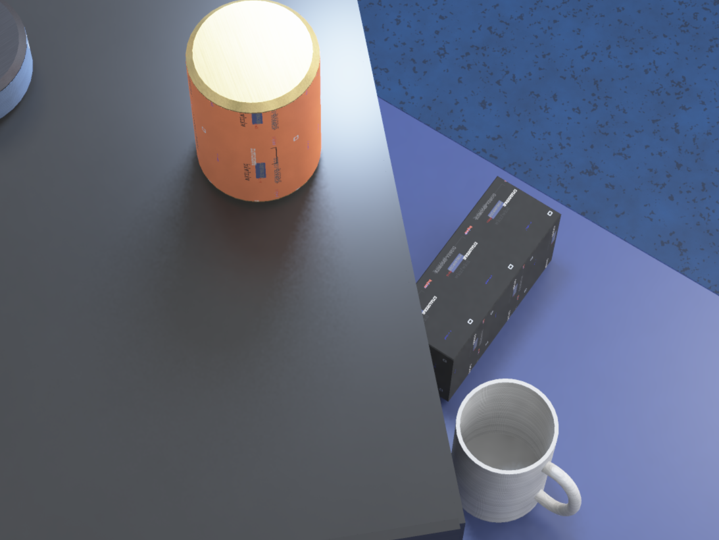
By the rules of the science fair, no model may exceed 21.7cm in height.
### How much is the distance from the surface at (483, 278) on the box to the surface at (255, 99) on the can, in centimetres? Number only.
57.2

